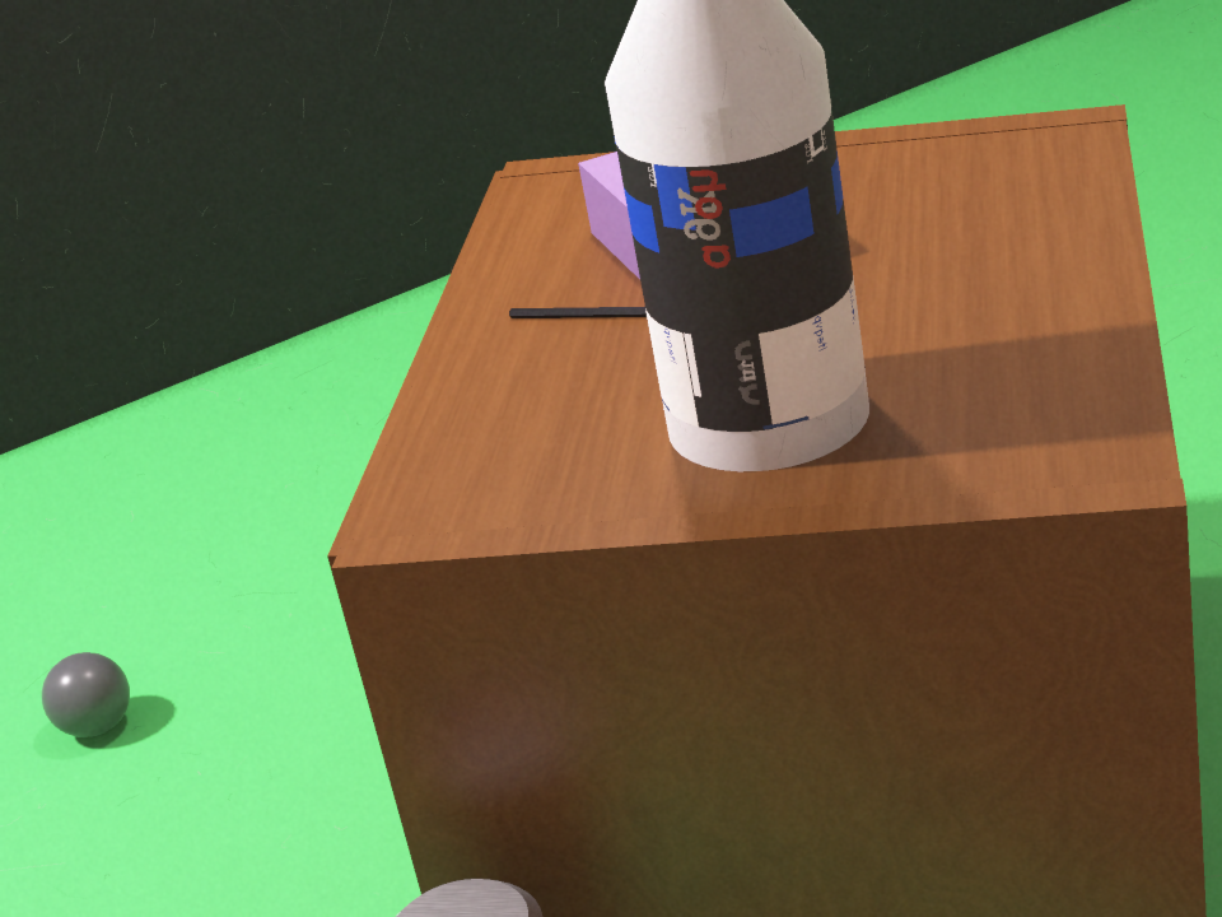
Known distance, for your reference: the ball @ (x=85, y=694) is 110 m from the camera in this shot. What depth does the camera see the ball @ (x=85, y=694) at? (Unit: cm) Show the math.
110 m can't be right, so I'll go by the picture.
Physical span ≈ 3.9 cm
Endpoints: (41, 694), (129, 694)
Apparent span = 129 − 41 = 88 px
Focal length ≈ 2270 px
Distance from the camera = focal length × physical span ÷ apparent span = 2270 × 3.9 ÷ 88 = 100.6 cm
